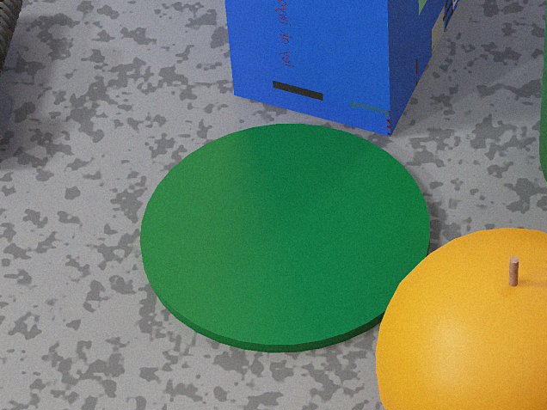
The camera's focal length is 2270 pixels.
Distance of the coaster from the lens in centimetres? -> 72.2 cm
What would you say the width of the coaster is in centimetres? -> 9.2 cm
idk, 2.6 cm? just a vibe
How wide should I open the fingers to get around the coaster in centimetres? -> 9.2 cm
